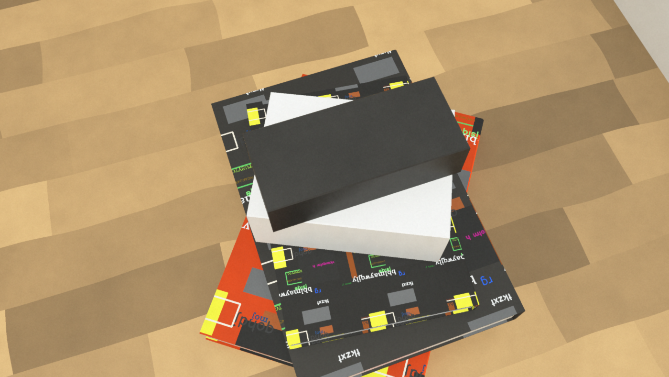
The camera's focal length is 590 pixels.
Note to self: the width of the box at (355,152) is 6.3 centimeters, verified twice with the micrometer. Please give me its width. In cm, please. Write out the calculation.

Physical span ≈ 6.3 cm (given)
Answer: 6.3 cm
